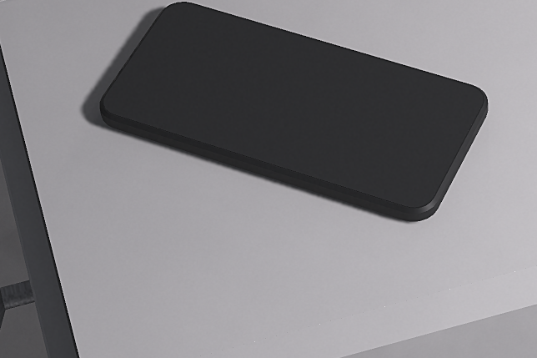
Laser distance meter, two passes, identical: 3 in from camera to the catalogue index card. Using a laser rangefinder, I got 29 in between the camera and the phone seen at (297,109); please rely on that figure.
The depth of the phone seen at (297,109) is 29 in.
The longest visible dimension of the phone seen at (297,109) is 5 in.
